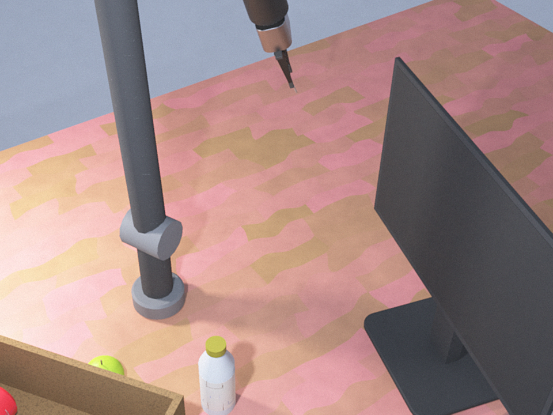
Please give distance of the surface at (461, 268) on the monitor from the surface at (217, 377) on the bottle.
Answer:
0.385m
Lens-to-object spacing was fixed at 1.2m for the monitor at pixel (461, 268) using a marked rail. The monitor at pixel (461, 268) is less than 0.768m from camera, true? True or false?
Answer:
false
